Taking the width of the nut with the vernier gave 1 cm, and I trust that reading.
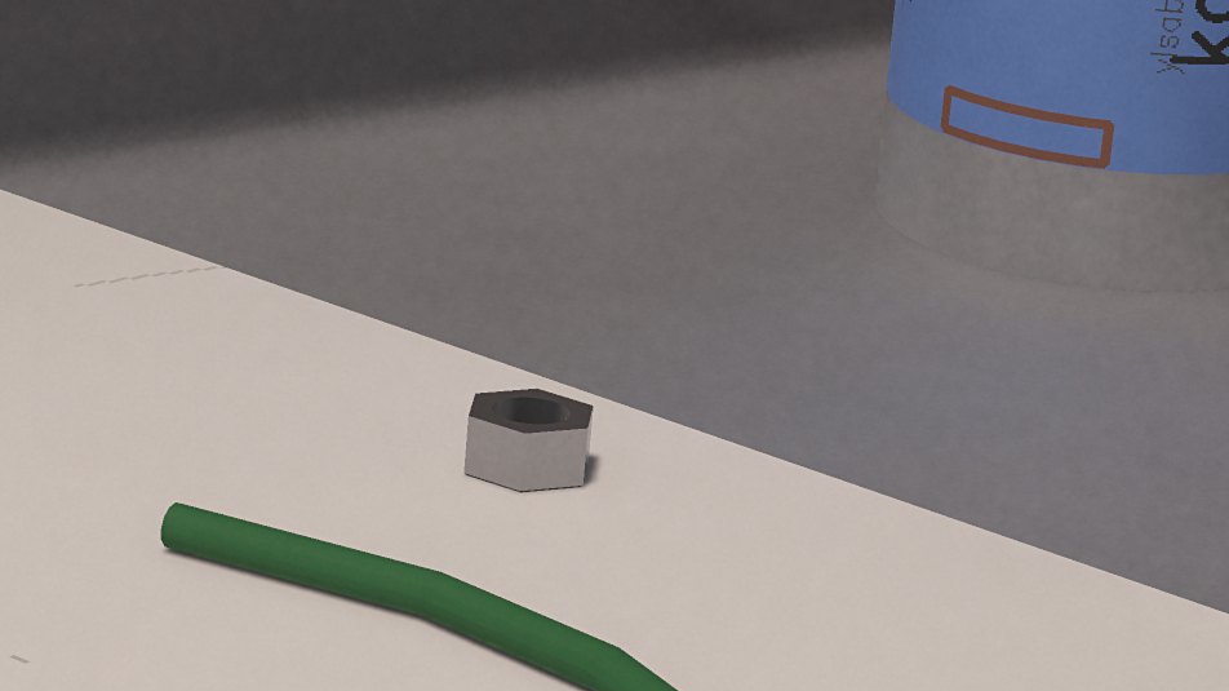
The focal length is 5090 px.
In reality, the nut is 1 cm wide.
